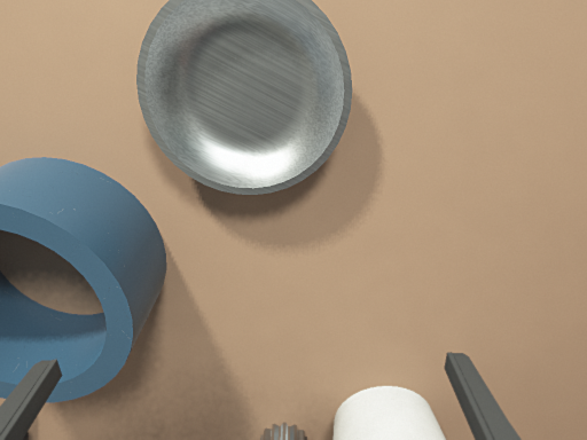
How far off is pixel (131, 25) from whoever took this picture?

16.7 cm

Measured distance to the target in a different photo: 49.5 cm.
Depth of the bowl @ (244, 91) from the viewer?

17.3 cm

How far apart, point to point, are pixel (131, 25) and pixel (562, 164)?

18.8 cm

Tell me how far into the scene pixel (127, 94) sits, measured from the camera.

17.8 cm

